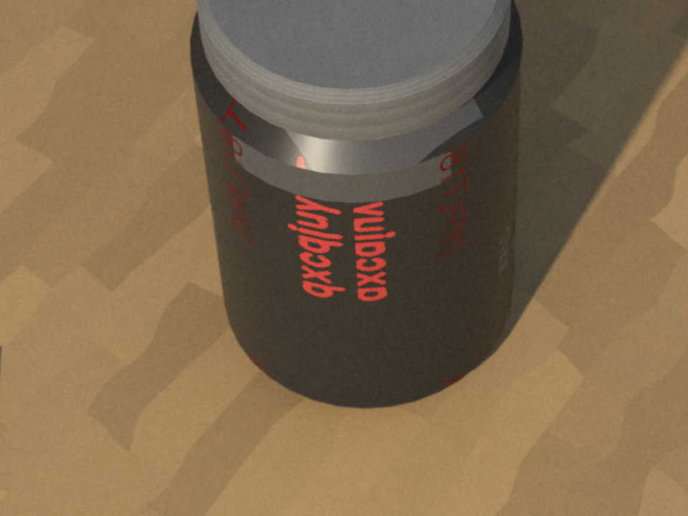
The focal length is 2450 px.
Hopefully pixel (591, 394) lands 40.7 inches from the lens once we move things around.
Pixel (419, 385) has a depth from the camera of 20.7 inches.
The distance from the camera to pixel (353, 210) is 18.4 inches.
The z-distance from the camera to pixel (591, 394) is 21.1 inches.
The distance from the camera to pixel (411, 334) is 20 inches.
